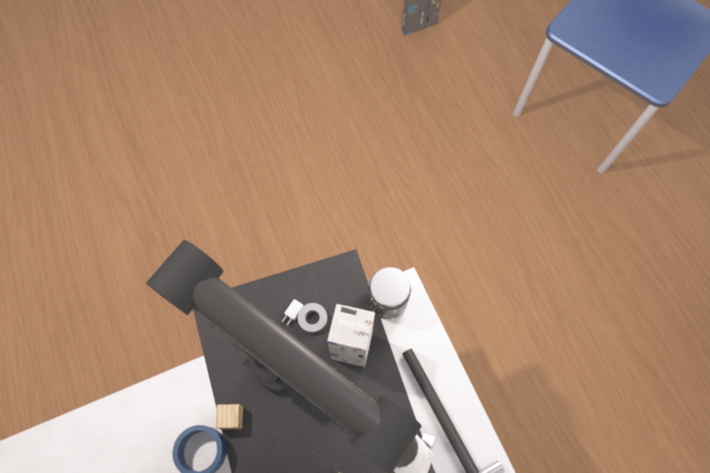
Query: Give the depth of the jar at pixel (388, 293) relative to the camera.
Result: It's roughly 119.4 cm from the lens.
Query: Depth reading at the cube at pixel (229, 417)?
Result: Its depth is about 116.7 cm.
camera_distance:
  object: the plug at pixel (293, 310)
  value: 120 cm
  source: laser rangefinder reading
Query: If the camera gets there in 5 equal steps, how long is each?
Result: That would be 24 cm.
